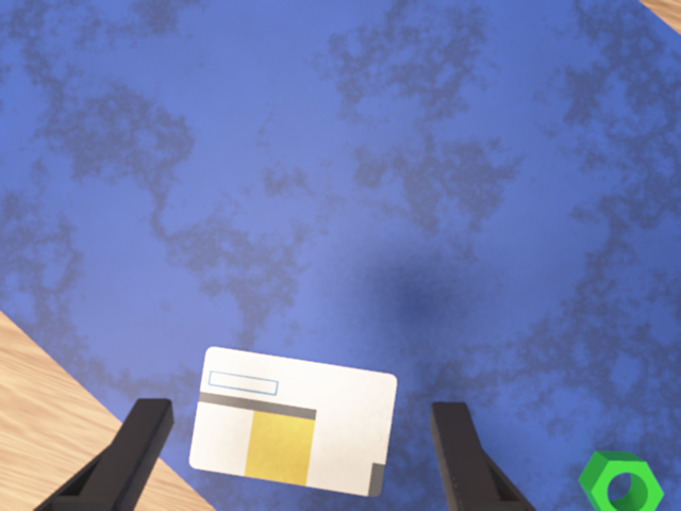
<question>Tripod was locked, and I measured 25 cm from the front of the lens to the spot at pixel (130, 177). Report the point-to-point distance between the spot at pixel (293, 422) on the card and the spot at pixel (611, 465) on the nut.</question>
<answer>13 cm</answer>
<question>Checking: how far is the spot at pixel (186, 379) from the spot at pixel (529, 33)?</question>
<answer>22 cm</answer>
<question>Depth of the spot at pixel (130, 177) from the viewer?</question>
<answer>25 cm</answer>
